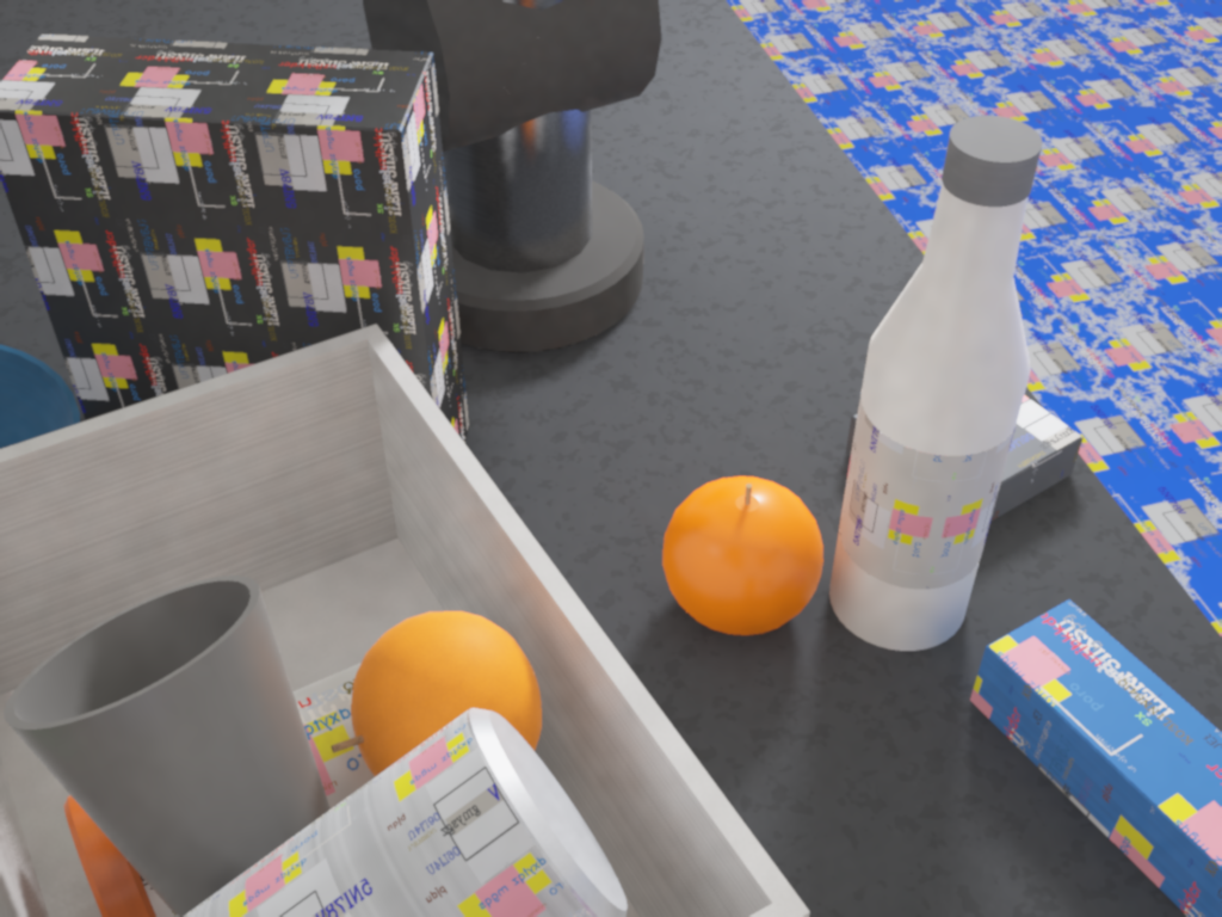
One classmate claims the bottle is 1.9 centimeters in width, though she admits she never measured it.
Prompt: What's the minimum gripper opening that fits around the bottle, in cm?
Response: 5.8

